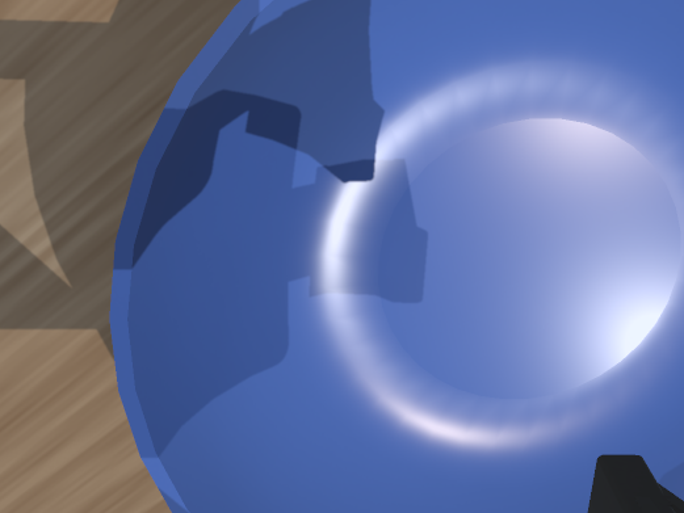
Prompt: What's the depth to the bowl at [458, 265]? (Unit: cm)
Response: 17.6 centimetres

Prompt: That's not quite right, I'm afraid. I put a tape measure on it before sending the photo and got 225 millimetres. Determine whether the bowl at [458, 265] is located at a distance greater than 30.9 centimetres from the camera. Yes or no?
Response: no

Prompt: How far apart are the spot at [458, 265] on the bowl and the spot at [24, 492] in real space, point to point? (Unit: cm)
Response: 15.2 centimetres

